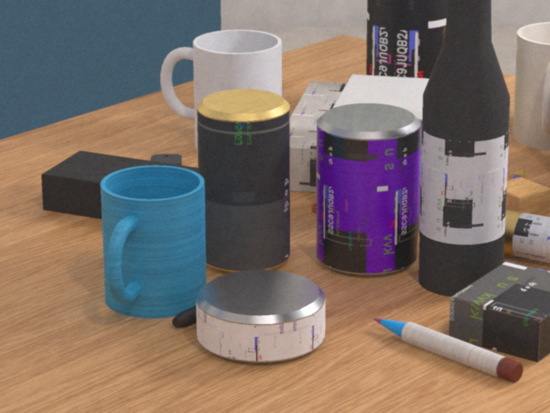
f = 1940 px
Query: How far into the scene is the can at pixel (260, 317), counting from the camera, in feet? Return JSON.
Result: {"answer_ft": 4.1}
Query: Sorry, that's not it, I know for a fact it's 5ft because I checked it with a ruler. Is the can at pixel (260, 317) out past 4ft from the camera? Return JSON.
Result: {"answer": true}
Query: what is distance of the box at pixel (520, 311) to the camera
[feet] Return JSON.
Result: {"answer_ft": 5.1}
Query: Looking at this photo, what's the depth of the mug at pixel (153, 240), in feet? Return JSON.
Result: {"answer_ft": 5.3}
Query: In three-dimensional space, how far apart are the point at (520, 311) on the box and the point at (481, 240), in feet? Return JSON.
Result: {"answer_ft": 0.4}
